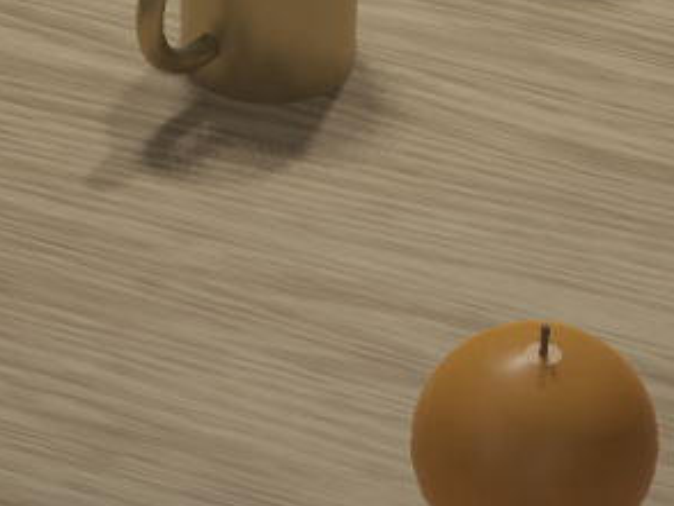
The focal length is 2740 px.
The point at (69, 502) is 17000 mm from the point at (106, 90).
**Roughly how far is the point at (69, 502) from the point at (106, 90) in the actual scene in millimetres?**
I think there's been a mix-up: it looks like 226 mm, not 17000 mm.

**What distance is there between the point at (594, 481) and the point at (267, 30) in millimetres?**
approximately 275 mm

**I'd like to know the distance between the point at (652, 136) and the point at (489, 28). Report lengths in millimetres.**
approximately 90 mm

